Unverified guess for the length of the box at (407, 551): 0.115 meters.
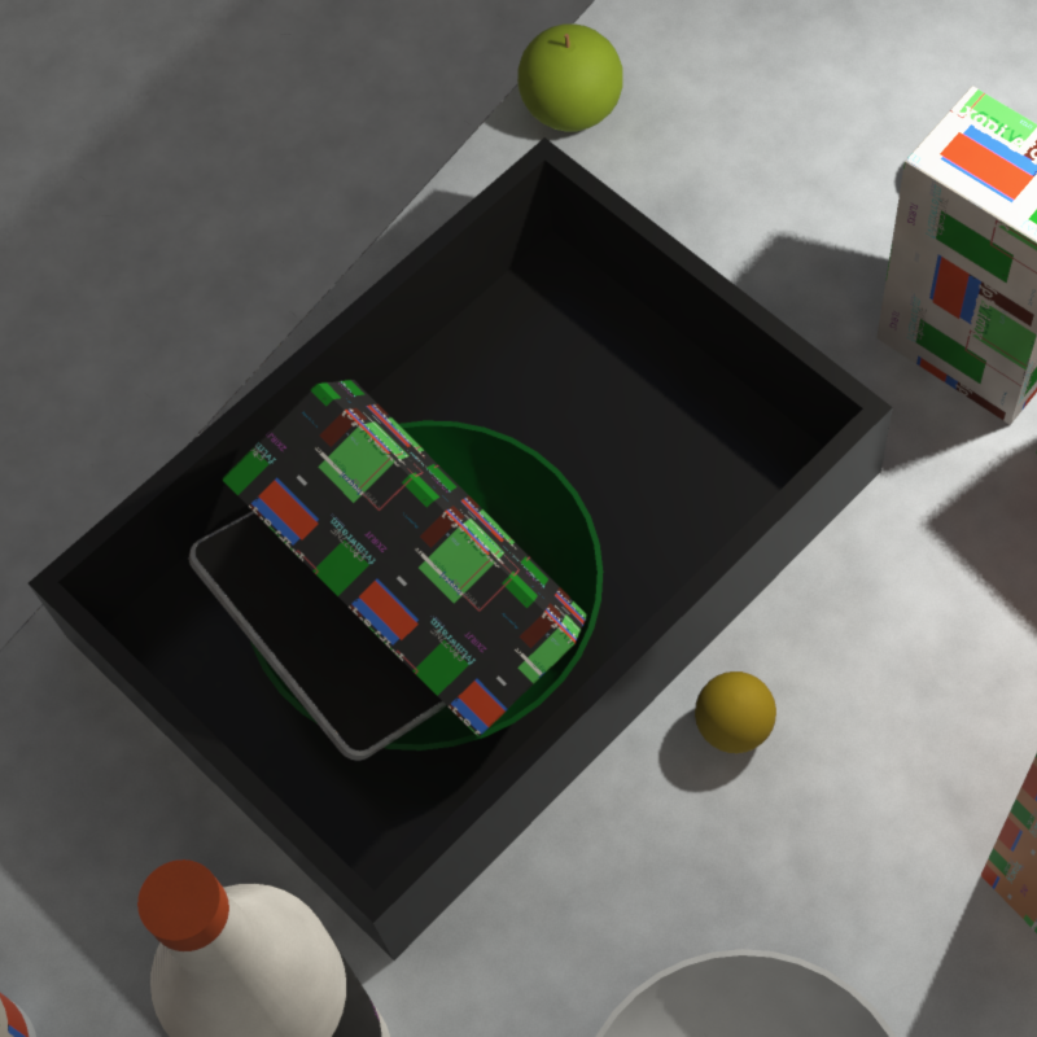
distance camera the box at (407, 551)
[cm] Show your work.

Real size ≈ 17.2 cm
Edge pixels: (280, 422), (536, 679)
Size in the image = √((536 − 280)² + (679 − 422)²) = 363 px
Focal length ≈ 2030 px
Depth = focal length × real size ÷ size in the image = 2030 × 17.2 ÷ 363 = 96.2 cm
